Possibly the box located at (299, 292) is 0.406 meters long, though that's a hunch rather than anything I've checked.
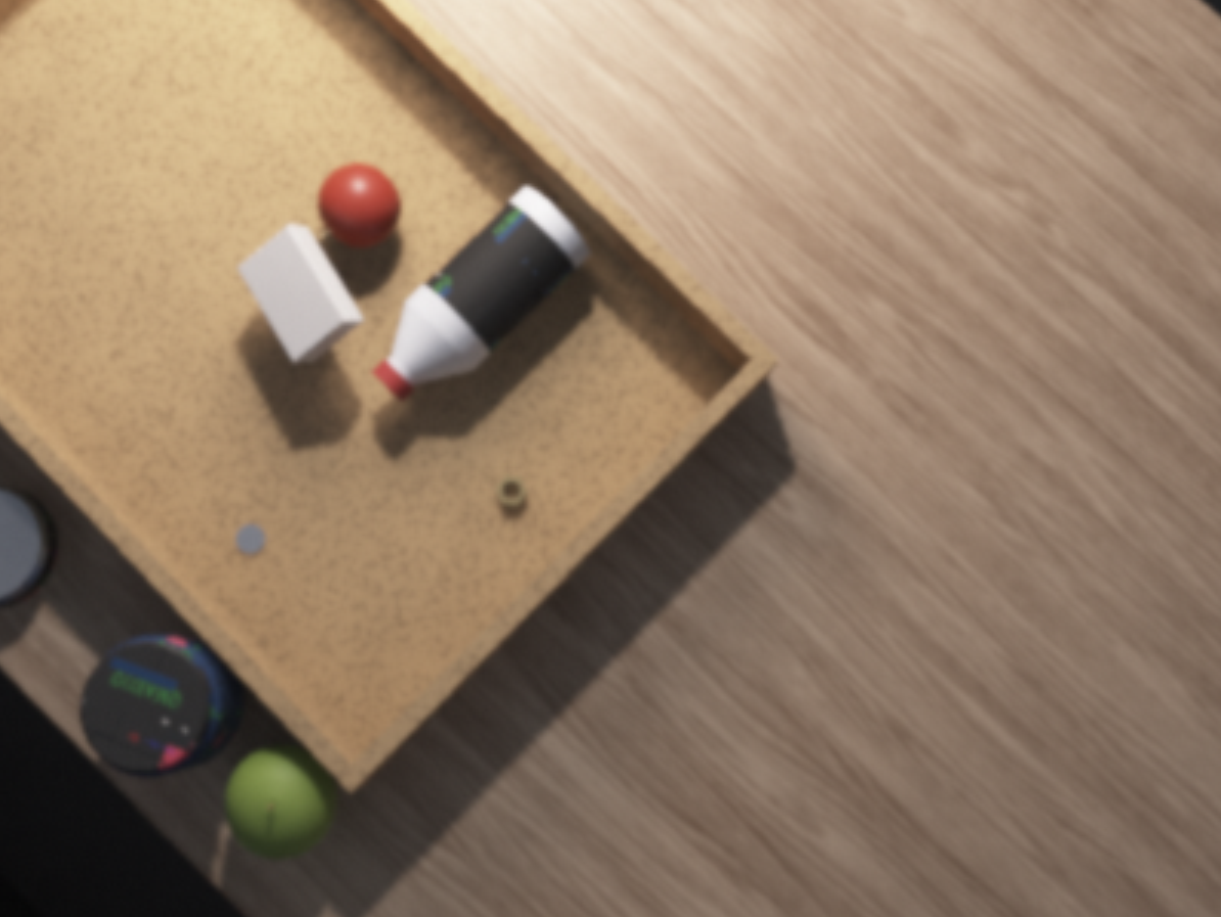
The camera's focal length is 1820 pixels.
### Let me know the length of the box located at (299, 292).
Roughly 0.082 meters.

